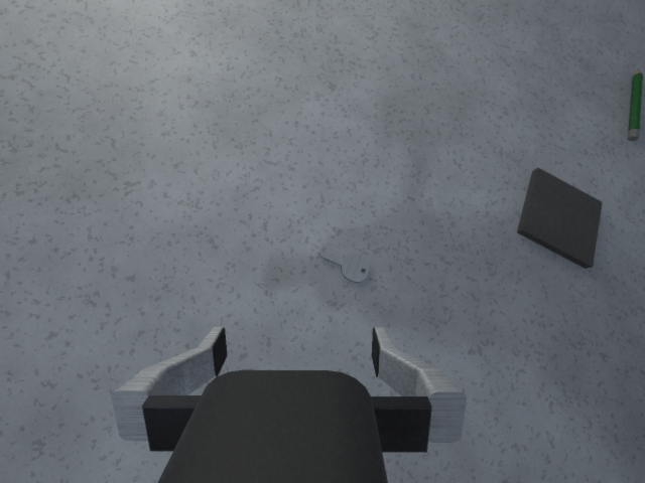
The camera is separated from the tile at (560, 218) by 328 millimetres.
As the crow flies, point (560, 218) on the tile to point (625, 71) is 276 millimetres.
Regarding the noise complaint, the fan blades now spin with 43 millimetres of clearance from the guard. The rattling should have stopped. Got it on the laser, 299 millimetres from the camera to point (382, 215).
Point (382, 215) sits 299 millimetres from the camera.
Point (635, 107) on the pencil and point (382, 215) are 372 millimetres apart.
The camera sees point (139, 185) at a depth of 264 millimetres.
